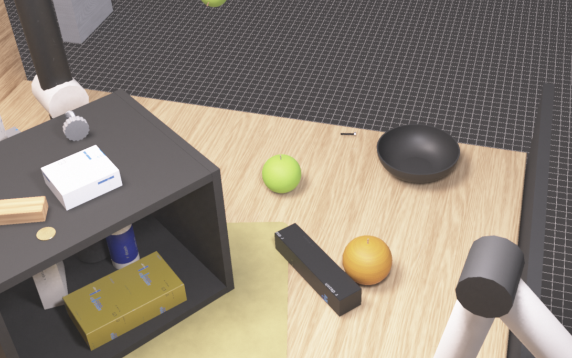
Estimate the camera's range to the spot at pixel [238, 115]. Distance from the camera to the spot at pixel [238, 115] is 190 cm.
190 cm
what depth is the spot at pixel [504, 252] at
87.8 cm
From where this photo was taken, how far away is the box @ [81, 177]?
121.8 cm
